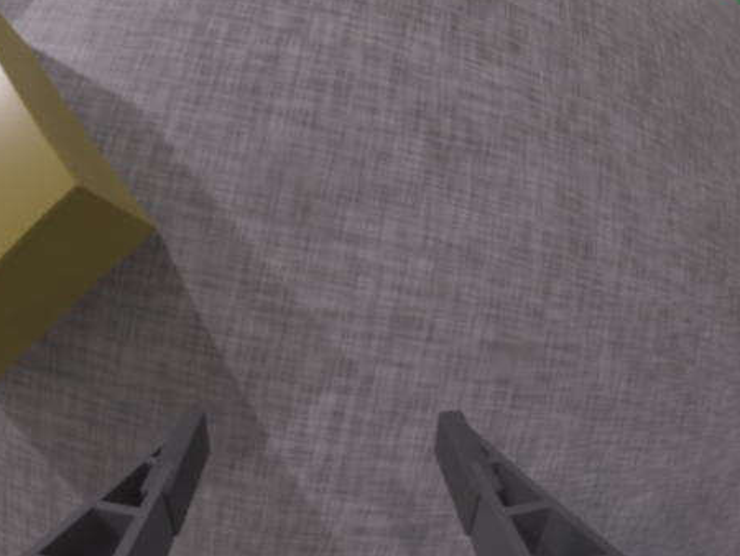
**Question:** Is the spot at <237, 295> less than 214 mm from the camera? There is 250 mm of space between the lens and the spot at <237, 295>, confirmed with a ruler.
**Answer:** No.

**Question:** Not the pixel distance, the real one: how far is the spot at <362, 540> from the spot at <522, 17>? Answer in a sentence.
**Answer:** I get 400 mm.

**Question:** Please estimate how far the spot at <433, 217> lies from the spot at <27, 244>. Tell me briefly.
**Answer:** 223 mm

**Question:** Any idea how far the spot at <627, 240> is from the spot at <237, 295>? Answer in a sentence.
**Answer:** I get 292 mm.

